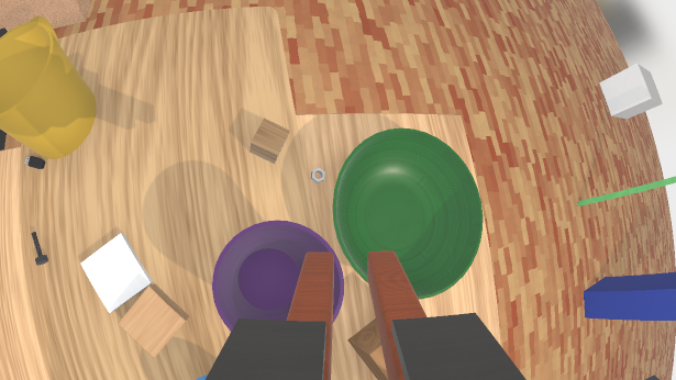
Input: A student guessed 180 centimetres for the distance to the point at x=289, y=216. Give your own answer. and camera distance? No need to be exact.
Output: 31 centimetres
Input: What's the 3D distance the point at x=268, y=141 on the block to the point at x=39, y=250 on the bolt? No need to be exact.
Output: 26 centimetres
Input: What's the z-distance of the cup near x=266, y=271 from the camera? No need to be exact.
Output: 29 centimetres
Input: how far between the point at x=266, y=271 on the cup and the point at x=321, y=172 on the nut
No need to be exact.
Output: 11 centimetres
